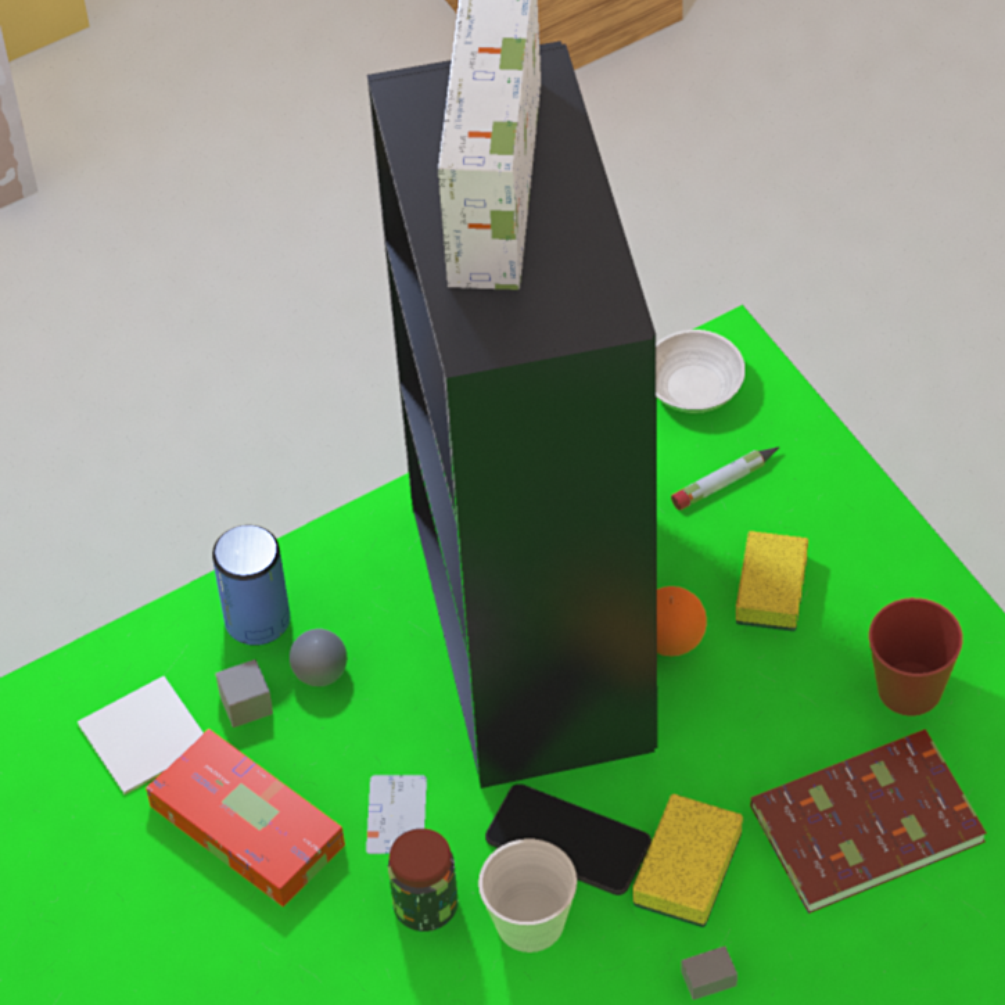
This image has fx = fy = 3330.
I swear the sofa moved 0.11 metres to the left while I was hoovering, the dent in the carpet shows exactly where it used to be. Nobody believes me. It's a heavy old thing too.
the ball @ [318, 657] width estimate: 0.06 metres
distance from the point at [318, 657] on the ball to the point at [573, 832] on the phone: 0.31 metres
